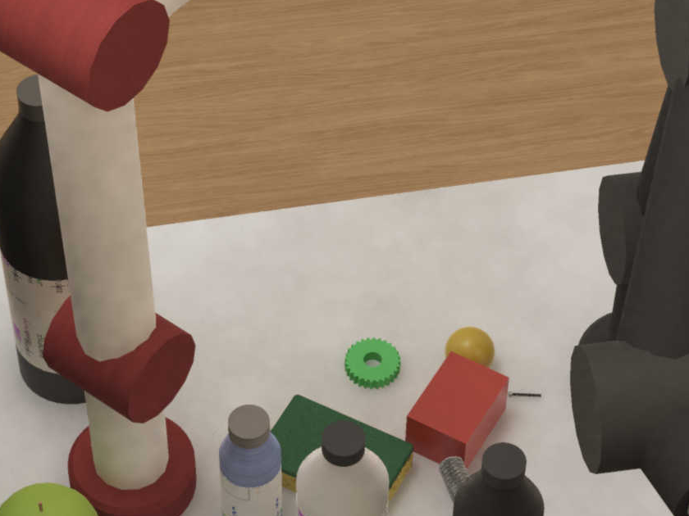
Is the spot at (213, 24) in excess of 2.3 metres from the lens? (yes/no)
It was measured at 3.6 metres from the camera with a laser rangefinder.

yes

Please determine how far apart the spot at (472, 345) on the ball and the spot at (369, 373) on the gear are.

approximately 0.1 metres

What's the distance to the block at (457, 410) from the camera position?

approximately 1.99 metres

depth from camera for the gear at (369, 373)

approximately 2.06 metres

